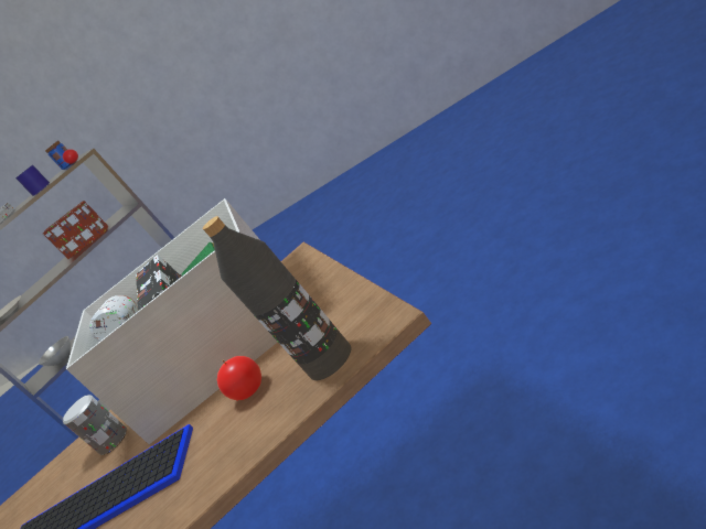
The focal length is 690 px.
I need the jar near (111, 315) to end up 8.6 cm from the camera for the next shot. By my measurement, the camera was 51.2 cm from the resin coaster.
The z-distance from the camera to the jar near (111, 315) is 136.8 cm.
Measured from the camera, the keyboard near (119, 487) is 122.7 cm away.
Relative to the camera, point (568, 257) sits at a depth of 238 cm.
